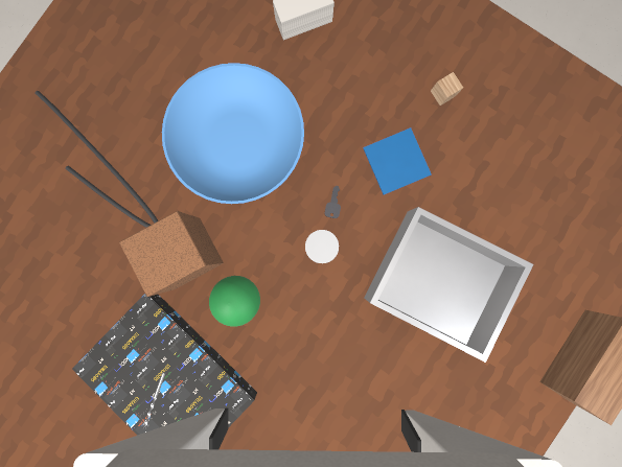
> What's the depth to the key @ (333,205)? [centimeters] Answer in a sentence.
It's about 40.9 centimetres away.
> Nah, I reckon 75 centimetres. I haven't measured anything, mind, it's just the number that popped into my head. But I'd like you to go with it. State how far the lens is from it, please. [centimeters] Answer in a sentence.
I'd say 40.9 centimetres.
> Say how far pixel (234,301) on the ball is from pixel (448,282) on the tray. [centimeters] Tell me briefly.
25.2 centimetres
